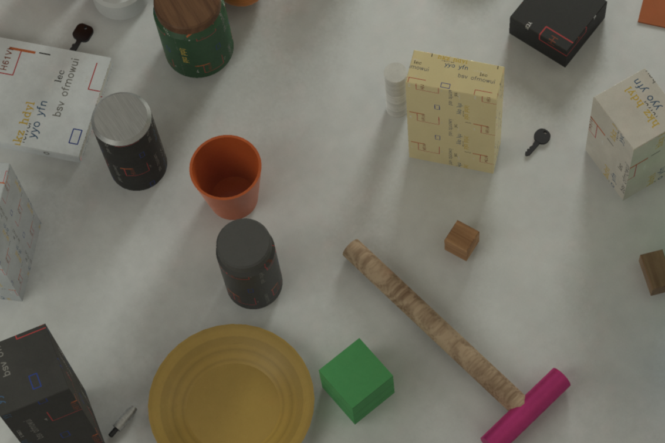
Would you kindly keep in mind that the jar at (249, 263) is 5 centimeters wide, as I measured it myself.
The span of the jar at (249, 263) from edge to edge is 5 centimeters.
